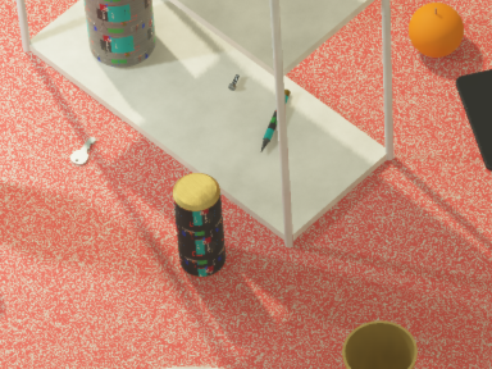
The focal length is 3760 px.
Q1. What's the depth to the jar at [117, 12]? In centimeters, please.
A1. 437

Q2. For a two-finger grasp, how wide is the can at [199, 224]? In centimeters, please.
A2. 5

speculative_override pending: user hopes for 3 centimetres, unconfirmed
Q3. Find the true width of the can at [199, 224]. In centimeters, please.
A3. 5

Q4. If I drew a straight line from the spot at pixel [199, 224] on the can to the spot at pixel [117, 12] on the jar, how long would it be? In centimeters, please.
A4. 31

